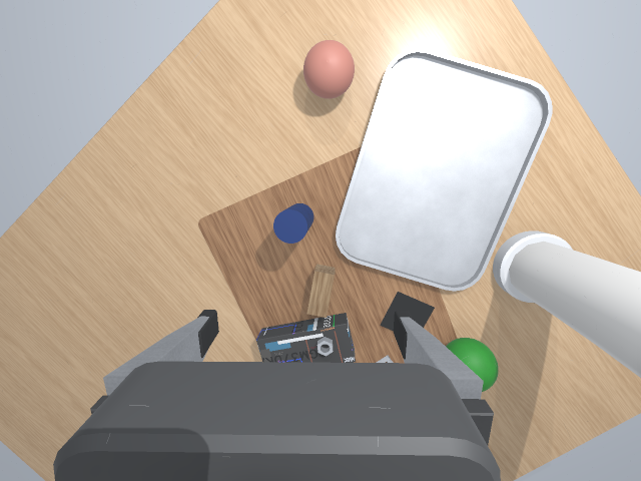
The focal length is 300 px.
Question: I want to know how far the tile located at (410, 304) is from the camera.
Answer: 0.406 m

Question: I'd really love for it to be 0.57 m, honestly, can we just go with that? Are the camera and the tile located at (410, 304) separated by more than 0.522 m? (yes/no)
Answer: no

